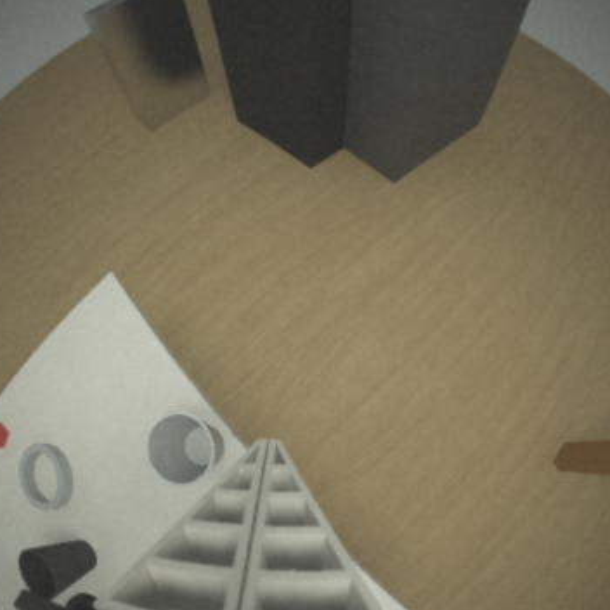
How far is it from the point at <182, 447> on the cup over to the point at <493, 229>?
1367 mm
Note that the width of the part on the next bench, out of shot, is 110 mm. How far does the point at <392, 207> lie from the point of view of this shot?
1265 mm
